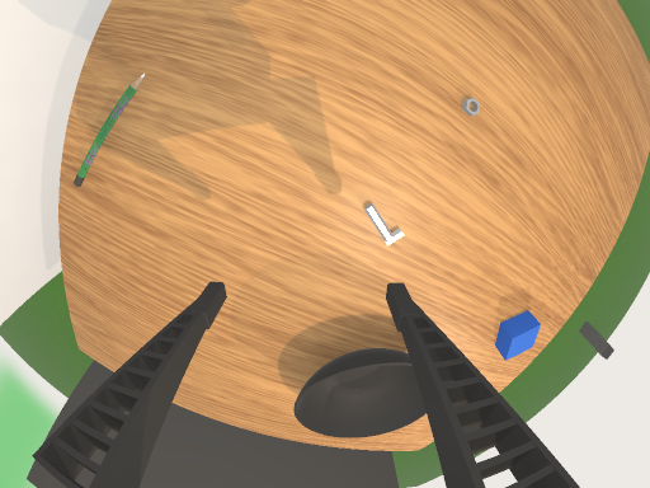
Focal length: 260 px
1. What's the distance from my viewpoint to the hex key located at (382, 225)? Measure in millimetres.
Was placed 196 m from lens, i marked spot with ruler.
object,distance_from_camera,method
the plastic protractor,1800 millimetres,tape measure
It looks closer to 196 millimetres, so I'd double-check that 196 m.
